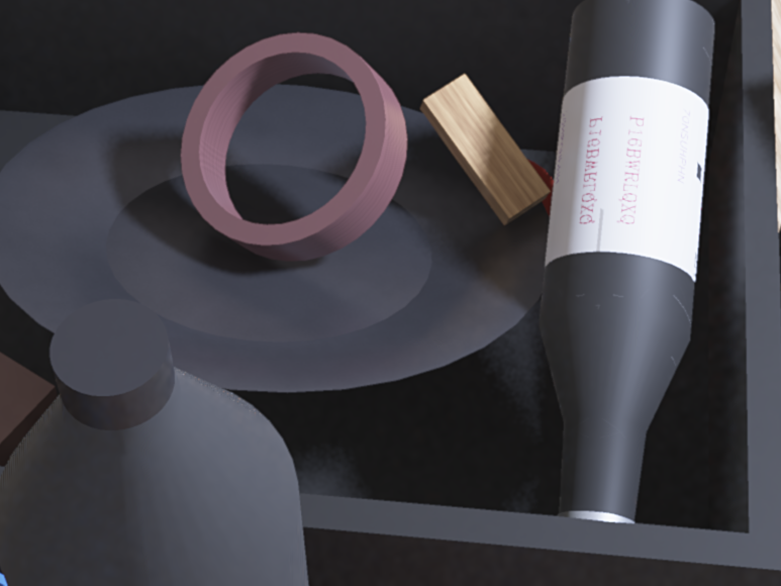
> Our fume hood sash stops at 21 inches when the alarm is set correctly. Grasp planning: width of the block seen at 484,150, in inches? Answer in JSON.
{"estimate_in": 0.9}
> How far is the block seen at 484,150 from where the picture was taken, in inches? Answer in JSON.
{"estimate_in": 30.8}
